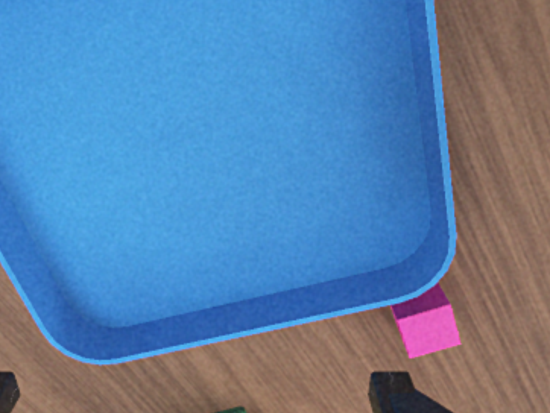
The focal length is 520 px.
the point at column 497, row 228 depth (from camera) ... 0.276 metres
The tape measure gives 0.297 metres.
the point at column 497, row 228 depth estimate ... 0.297 metres
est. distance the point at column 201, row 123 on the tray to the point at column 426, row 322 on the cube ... 0.162 metres
